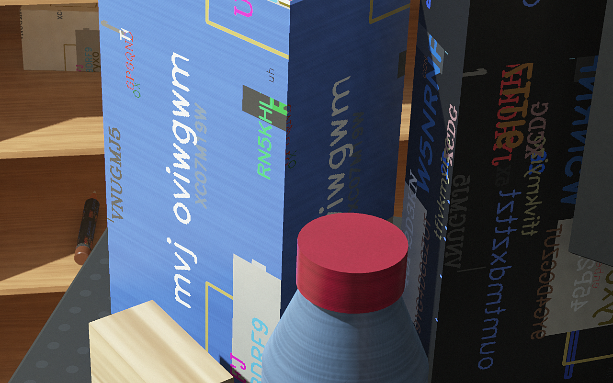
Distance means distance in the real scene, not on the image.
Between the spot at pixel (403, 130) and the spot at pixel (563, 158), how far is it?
1065 mm
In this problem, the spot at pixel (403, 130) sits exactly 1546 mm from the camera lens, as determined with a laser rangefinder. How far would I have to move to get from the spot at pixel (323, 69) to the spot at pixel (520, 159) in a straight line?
I get 72 mm.
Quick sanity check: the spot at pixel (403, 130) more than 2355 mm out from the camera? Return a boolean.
false
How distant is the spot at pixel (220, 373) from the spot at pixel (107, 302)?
Straight line: 115 mm.
